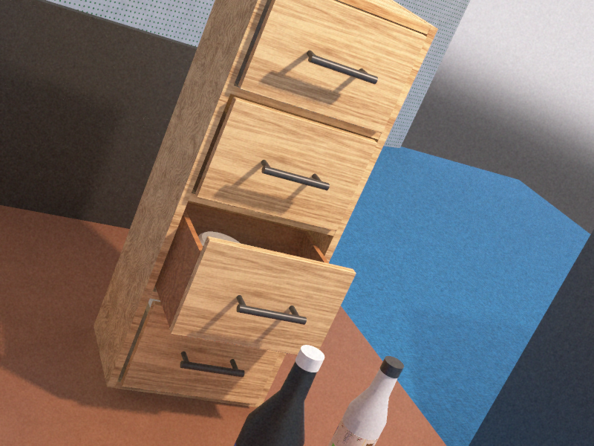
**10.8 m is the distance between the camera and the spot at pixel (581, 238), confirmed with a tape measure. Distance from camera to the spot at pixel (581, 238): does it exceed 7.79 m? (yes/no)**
Yes.

